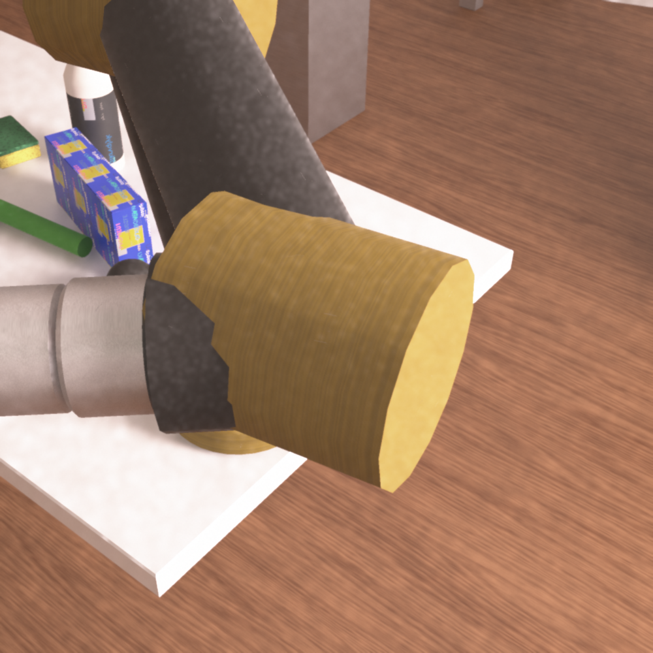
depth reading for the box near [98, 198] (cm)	103.6
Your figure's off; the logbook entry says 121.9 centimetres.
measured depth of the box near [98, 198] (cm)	121.9
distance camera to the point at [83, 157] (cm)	129.2
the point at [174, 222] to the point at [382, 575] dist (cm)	153.7
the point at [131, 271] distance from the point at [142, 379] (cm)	70.4
